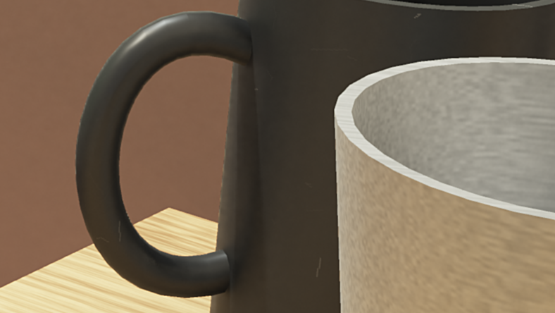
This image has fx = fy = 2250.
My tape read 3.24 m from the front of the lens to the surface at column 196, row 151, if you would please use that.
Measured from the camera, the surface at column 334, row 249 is 0.49 m away.
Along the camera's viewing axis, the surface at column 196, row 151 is 3.24 m out.
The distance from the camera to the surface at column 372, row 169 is 0.38 m.
